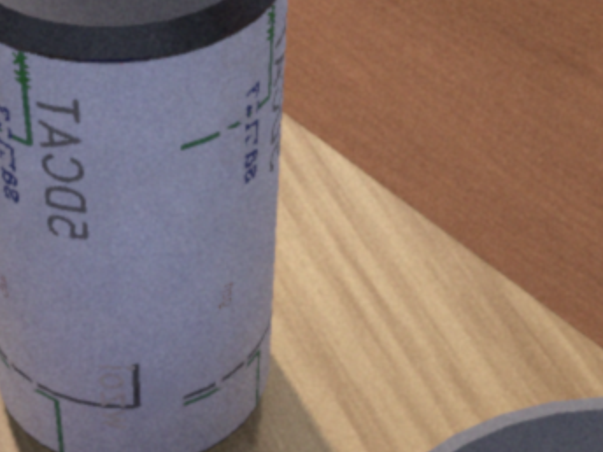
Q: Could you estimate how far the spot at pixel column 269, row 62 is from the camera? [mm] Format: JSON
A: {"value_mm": 261}
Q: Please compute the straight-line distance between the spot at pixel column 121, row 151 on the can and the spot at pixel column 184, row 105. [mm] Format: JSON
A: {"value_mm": 14}
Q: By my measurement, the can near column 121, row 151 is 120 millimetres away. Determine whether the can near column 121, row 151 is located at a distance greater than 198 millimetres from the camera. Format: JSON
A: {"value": false}
